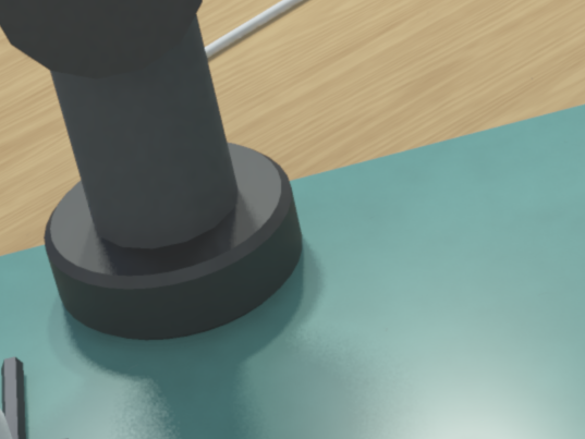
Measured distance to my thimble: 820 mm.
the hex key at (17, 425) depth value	852 mm.
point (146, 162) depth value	869 mm.
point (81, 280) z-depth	890 mm.
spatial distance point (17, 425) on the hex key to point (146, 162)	122 mm.
